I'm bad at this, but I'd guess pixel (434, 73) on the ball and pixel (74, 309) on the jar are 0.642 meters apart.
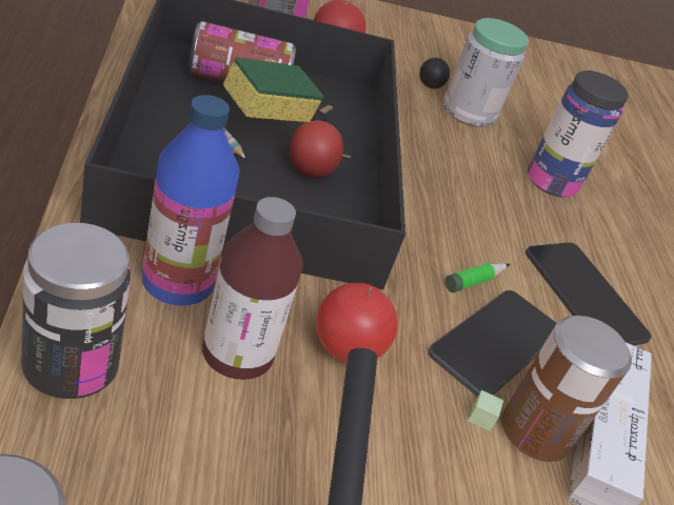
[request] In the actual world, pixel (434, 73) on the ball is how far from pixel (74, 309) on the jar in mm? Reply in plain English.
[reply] 715 mm
